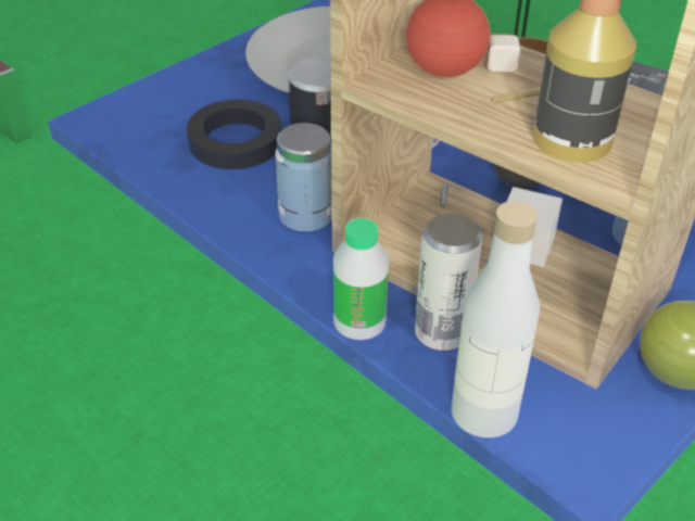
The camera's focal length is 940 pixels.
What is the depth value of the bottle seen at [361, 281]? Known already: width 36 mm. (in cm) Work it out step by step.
Real size = 3.6 cm (as stated)
Opposite edges: (333, 278), (387, 278)
Size in pixels = 387 - 333 = 54 px
Distance from the camera = focal length * real size / size in pixels = 940 * 3.6 / 54 = 62.7 cm
